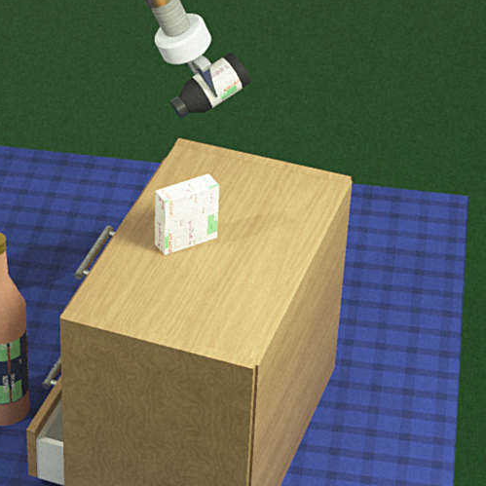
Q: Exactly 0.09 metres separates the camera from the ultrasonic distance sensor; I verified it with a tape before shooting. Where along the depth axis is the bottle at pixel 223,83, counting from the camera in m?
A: 2.62 metres
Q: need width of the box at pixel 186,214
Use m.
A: 0.08 metres
